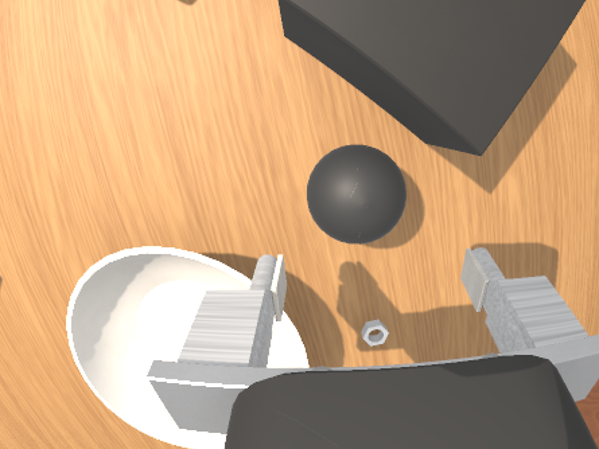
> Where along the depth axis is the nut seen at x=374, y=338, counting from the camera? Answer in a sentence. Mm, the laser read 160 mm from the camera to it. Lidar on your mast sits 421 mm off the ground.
It's 160 mm away.
